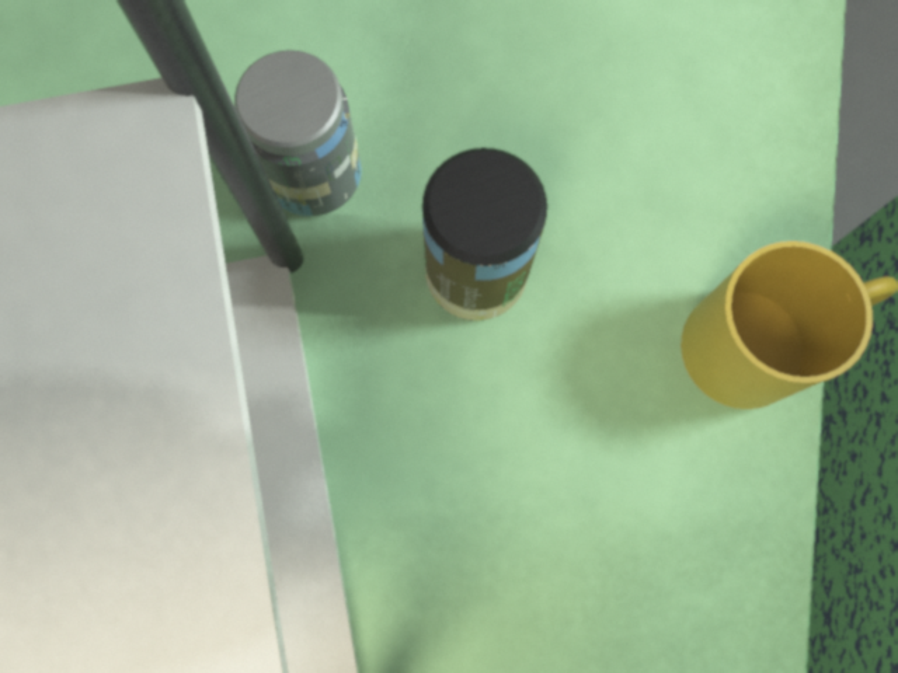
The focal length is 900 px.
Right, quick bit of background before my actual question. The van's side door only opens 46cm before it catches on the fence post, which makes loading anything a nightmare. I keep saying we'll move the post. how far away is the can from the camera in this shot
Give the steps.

Real size ≈ 6.1 cm
Opposite edges: (424, 234), (542, 234)
Size in the image = 542 - 424 = 118 px
Distance = focal length · real size / size in the image = 900 · 6.1 / 118 = 46.5 cm
